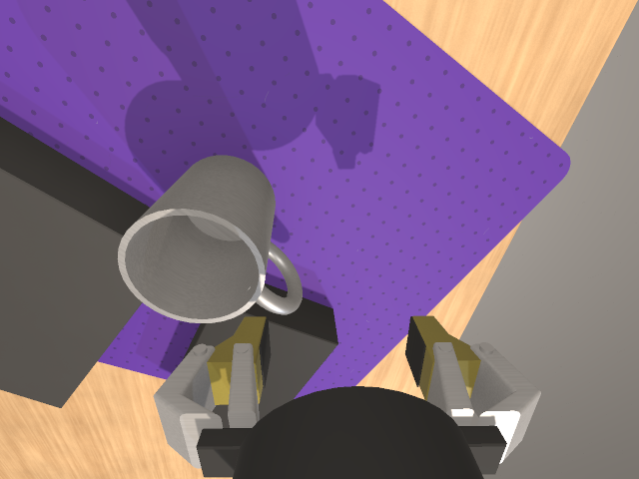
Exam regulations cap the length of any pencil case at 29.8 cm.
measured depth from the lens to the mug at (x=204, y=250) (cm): 20.4
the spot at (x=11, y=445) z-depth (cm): 34.7
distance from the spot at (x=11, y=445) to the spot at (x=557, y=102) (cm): 62.2
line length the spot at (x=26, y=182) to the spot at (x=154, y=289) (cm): 8.9
